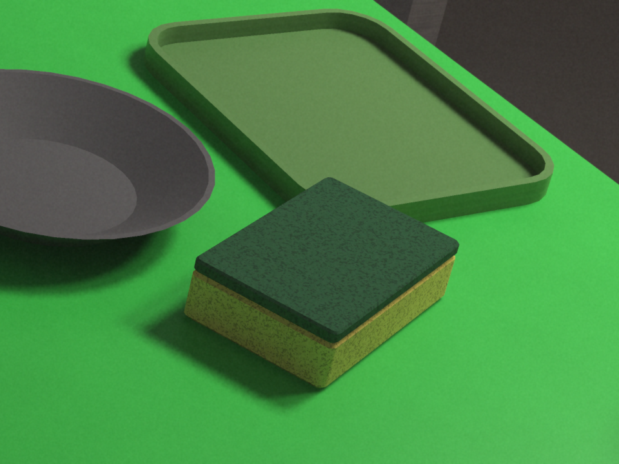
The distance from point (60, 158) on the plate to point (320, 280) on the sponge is 16cm.
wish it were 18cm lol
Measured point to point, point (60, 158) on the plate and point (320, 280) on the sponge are 16cm apart.
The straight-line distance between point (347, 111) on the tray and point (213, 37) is 9cm.
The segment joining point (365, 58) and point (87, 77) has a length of 16.6cm.
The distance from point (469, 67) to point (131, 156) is 169.6cm.
